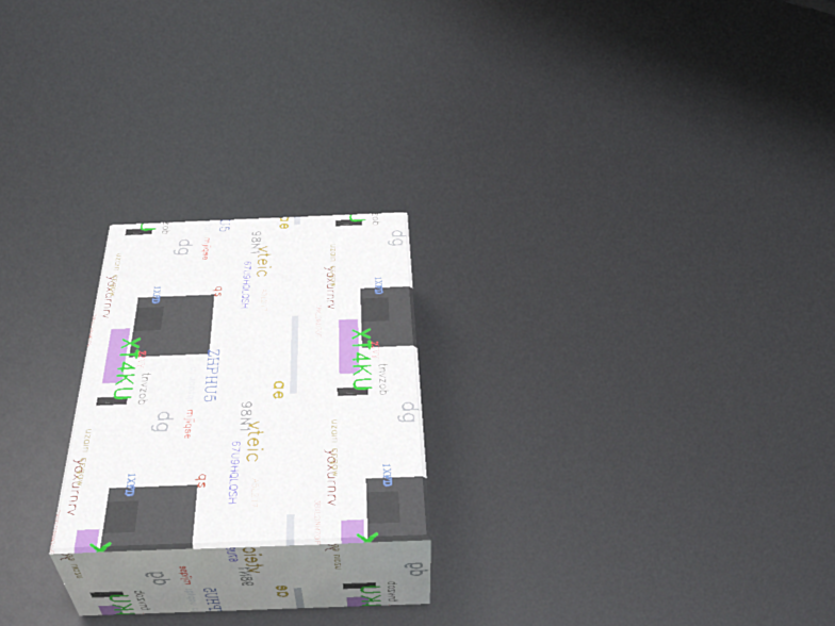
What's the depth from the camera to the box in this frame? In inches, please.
Approximately 9.2 inches.
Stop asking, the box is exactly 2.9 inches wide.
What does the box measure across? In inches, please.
The stated value is 2.9 inches.
